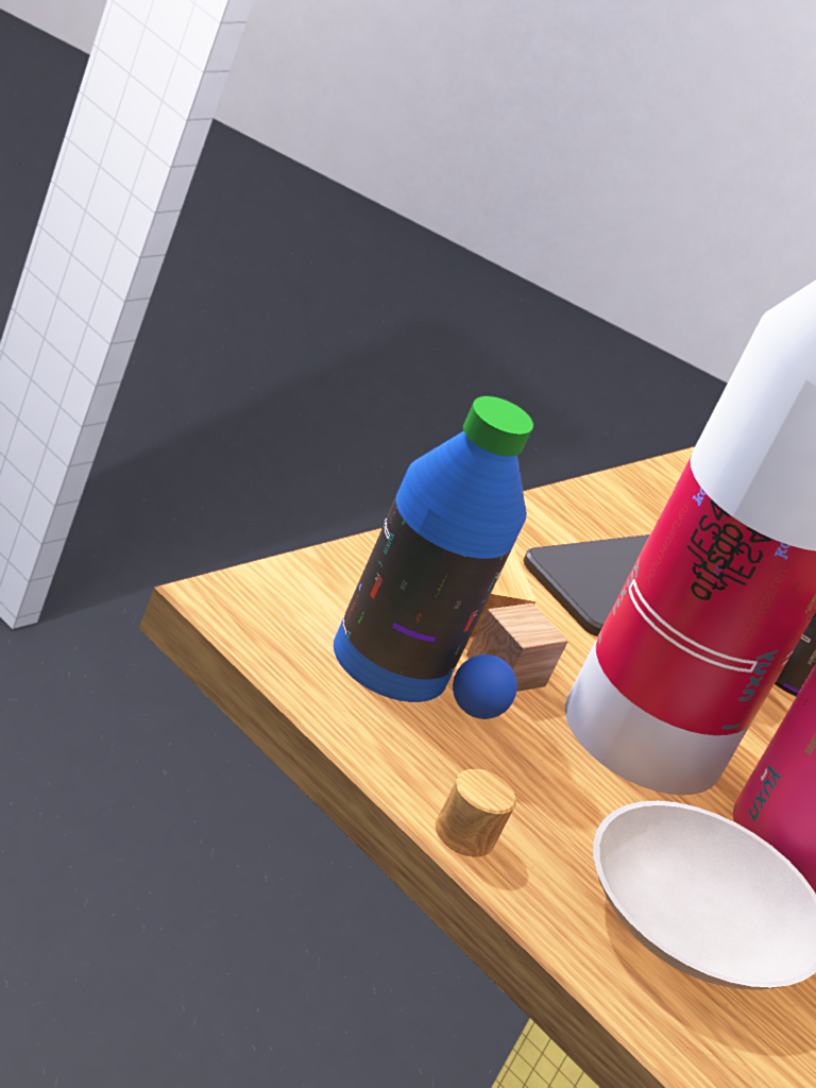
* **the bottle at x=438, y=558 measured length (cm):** 15.8
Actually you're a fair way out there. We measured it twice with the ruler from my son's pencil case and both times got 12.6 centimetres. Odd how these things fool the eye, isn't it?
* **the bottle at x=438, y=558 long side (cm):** 12.6
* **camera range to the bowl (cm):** 85
